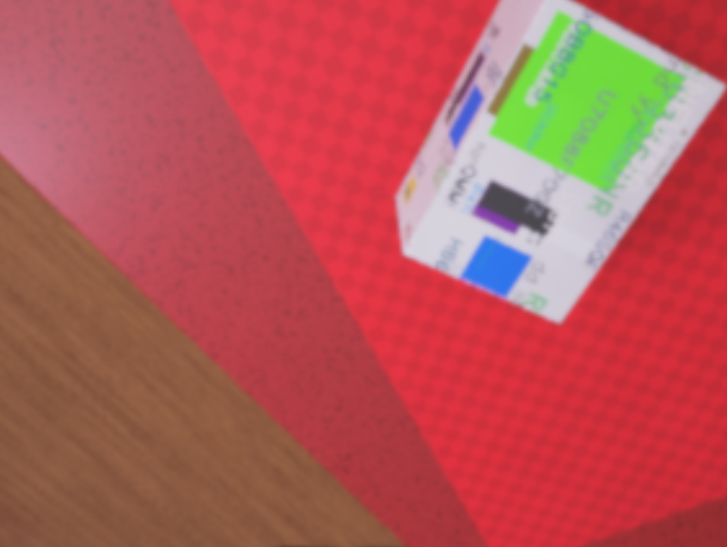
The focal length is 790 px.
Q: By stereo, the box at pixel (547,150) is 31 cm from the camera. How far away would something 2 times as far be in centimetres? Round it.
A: That comes to 62 cm.
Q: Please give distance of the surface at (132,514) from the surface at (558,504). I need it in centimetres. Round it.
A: I get 105 cm.
